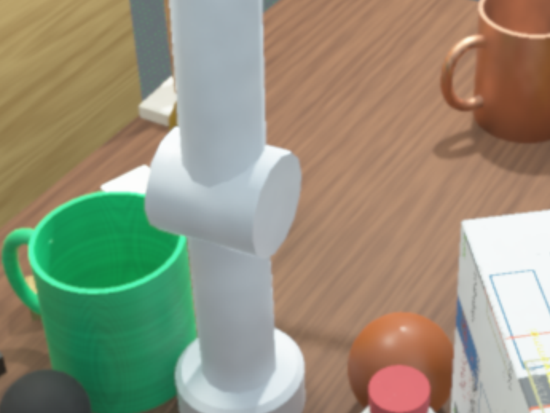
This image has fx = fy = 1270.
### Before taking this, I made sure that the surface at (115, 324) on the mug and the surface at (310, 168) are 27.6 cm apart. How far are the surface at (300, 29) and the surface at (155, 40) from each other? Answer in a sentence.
I get 174.7 cm.

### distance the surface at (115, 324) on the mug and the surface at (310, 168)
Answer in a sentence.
It comes to 27.6 cm.

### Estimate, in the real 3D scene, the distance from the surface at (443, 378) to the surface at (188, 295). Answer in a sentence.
I get 16.5 cm.

